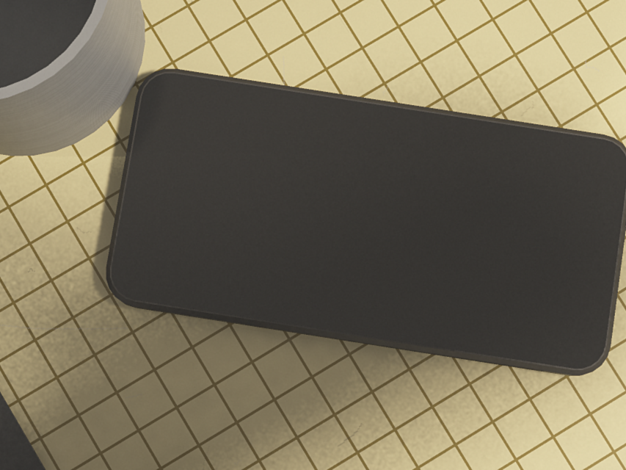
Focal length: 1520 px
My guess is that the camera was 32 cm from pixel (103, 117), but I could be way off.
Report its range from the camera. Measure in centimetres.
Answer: Roughly 48 cm.
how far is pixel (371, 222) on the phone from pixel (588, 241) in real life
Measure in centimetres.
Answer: Roughly 7 cm.
